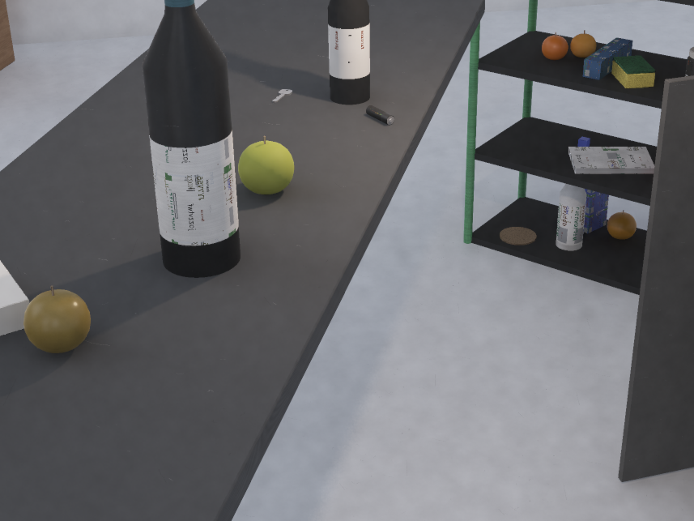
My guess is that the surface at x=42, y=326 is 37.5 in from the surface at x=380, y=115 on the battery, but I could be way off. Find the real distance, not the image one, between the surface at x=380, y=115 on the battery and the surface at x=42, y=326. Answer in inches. 27 in
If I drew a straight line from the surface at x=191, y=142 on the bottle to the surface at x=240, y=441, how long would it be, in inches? 13.3 in
